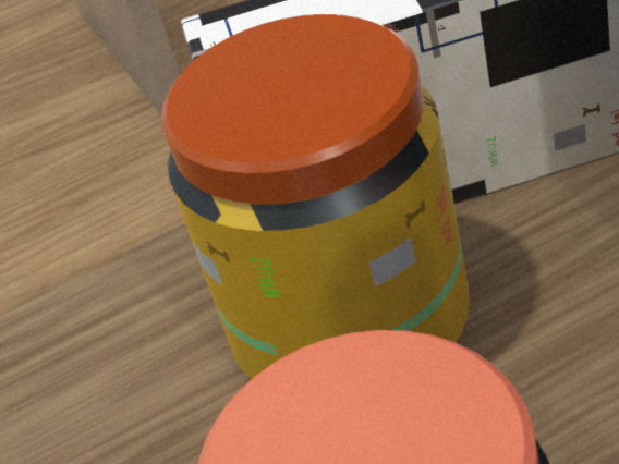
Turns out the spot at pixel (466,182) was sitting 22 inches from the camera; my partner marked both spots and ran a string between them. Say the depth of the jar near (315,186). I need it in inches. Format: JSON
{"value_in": 16.3}
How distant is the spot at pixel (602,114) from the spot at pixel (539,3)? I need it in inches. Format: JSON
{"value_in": 2.8}
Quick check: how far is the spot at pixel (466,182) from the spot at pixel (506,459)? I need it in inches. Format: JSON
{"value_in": 11.2}
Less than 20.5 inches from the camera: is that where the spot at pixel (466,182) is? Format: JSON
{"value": false}
